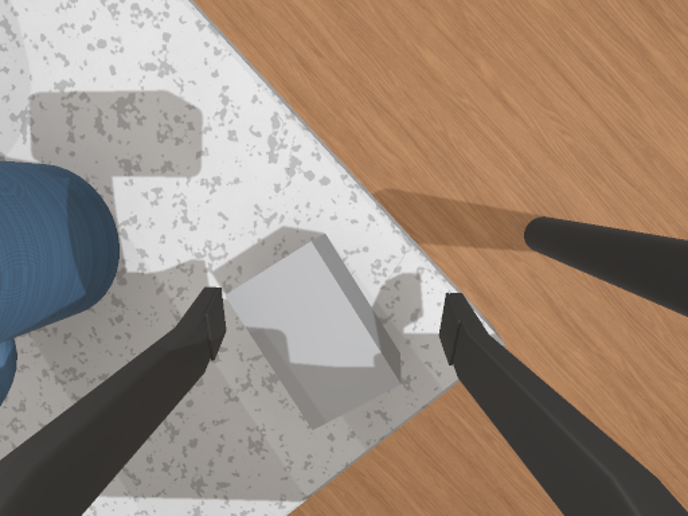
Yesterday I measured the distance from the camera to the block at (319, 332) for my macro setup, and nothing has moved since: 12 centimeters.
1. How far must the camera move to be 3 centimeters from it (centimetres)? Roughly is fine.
9
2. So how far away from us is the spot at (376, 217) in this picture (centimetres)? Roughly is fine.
14
